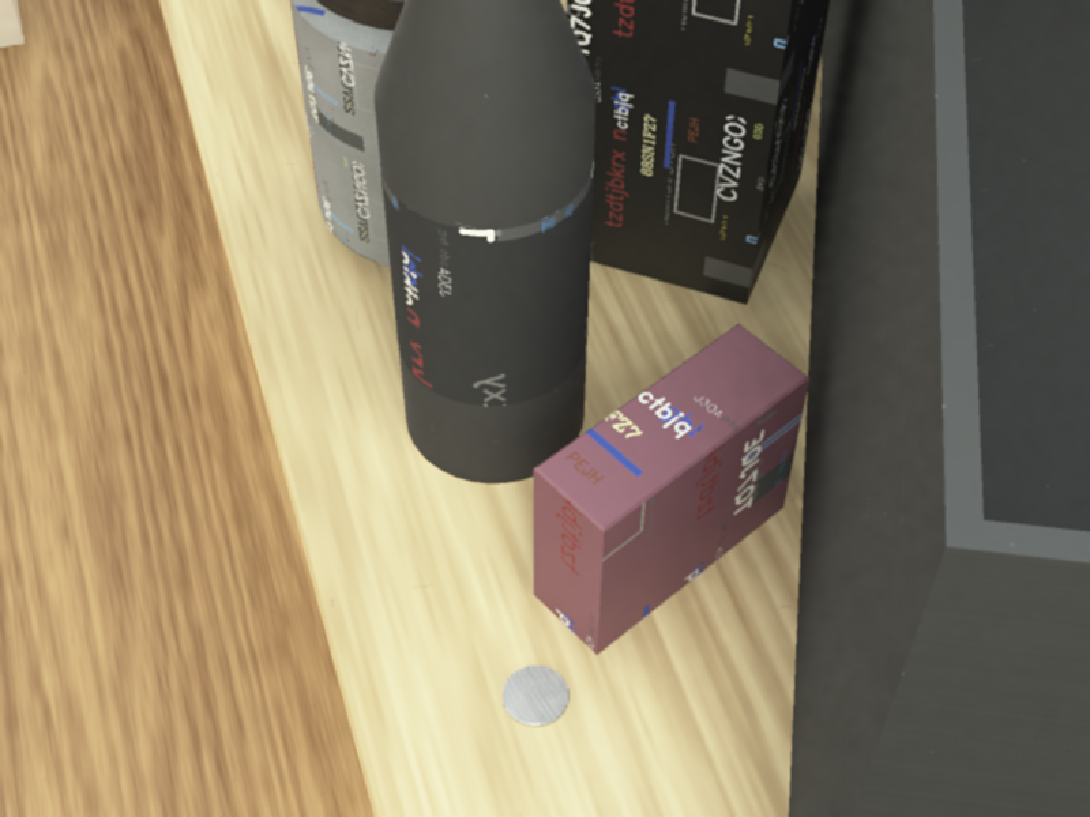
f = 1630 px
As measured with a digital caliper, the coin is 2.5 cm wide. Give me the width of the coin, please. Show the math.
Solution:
Physical size = 2.5 cm (as stated)
No estimate is needed, so the answer is 2.5 cm.
